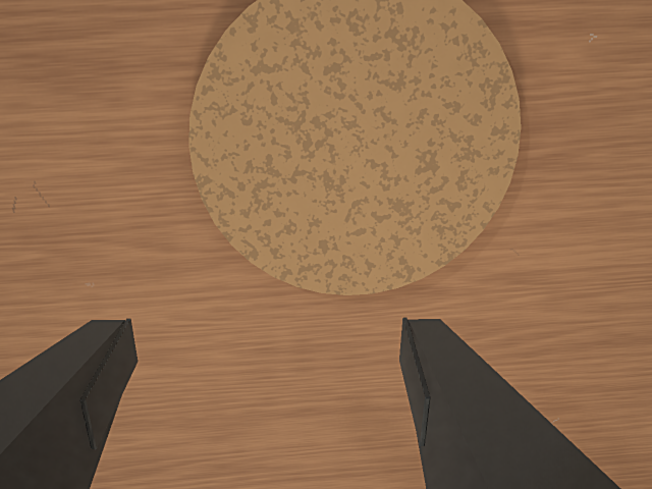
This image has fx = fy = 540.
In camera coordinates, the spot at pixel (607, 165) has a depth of 6.6 inches.
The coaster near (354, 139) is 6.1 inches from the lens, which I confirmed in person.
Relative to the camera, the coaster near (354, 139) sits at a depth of 6.1 inches.
